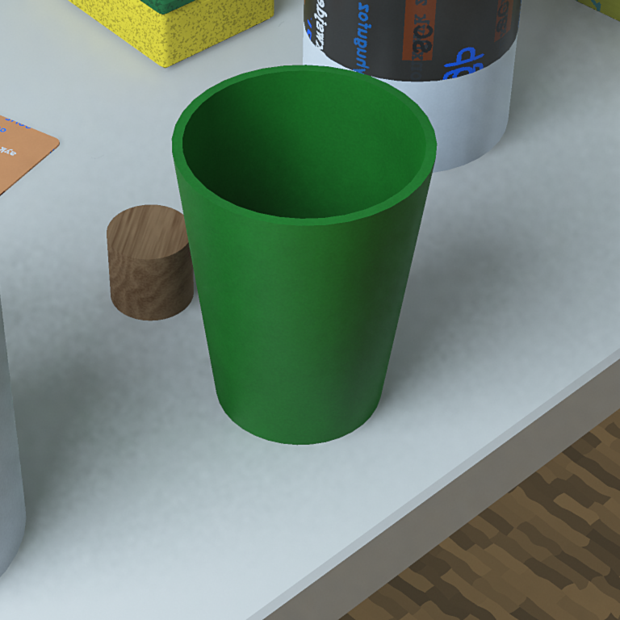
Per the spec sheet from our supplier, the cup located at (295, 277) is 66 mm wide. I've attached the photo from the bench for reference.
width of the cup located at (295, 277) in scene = 66 mm
